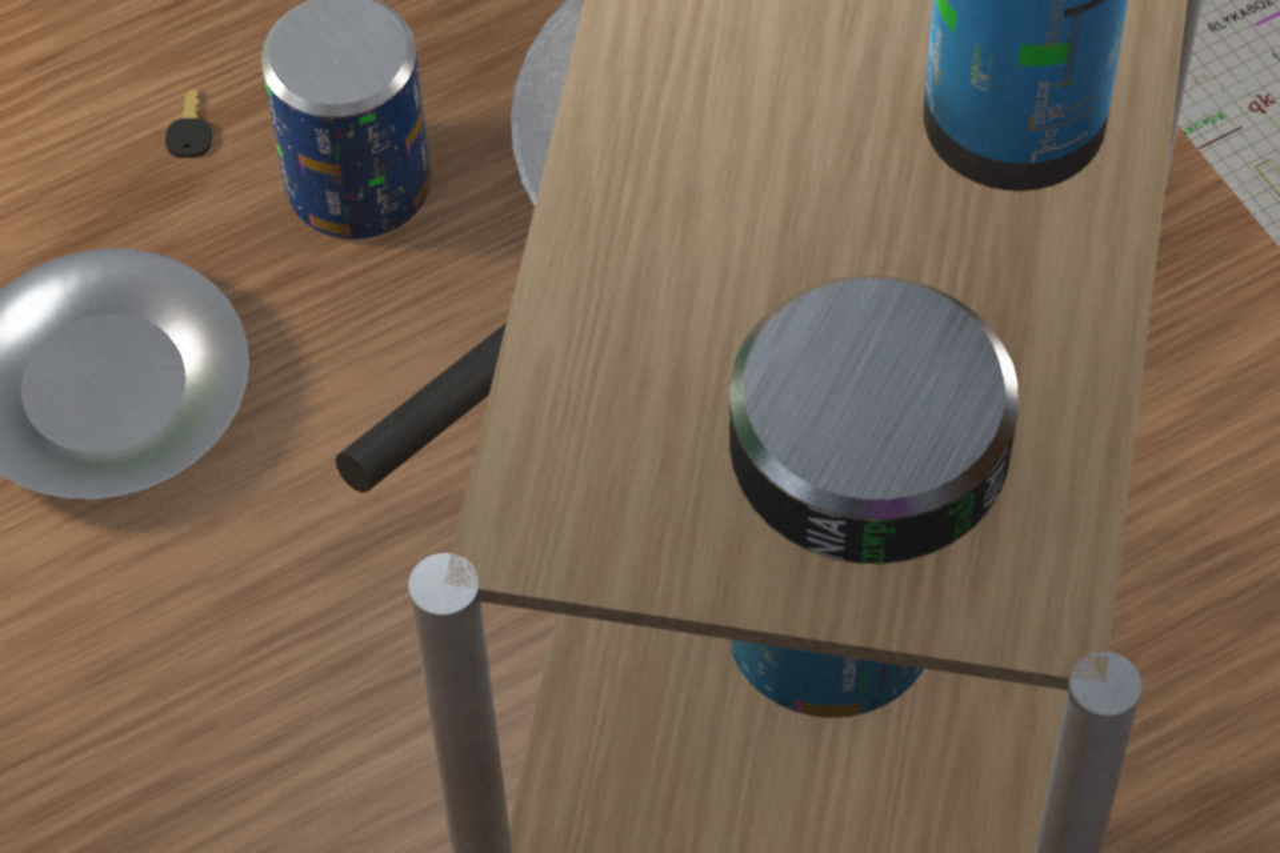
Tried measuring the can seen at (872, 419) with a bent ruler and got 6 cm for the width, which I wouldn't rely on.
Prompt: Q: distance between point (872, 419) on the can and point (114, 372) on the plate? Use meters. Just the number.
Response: 0.719

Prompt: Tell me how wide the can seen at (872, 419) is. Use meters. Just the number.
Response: 0.083

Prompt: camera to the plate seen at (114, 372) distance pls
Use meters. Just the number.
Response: 1.599

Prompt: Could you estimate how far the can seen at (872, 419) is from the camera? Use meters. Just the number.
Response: 0.958

